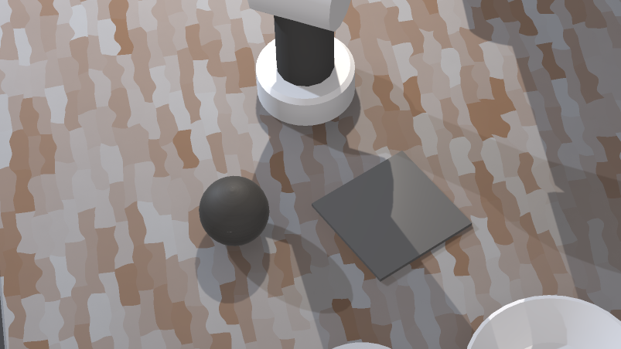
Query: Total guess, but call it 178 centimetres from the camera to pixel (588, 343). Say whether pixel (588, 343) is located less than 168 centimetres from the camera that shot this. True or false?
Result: True
